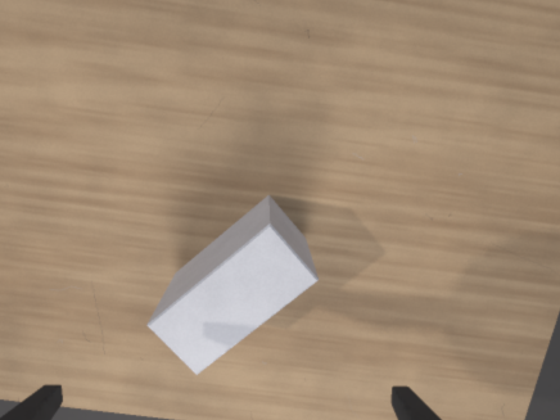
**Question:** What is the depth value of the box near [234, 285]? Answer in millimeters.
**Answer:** approximately 187 mm

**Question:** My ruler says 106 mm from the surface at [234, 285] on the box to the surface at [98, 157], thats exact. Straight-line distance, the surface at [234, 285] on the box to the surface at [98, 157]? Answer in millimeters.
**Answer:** 106 mm

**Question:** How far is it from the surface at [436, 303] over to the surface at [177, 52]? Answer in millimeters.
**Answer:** approximately 184 mm

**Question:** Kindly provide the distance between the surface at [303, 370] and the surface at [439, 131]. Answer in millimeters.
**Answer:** approximately 146 mm

